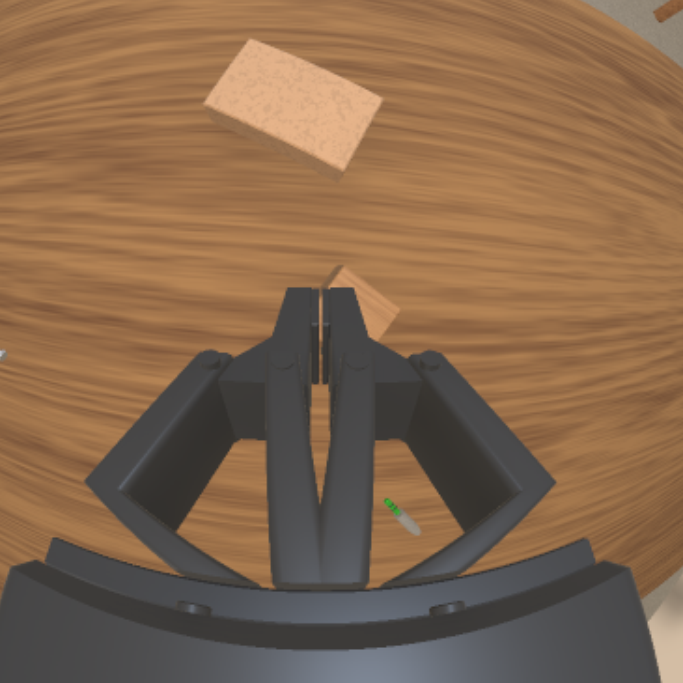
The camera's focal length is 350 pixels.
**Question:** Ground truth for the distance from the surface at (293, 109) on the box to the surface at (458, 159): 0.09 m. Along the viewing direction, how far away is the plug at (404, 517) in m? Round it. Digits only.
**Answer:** 0.19

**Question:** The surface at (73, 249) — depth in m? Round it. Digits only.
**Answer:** 0.15

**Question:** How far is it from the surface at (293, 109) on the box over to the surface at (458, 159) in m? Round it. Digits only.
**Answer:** 0.09

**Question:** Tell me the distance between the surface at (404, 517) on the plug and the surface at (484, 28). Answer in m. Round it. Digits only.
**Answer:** 0.3

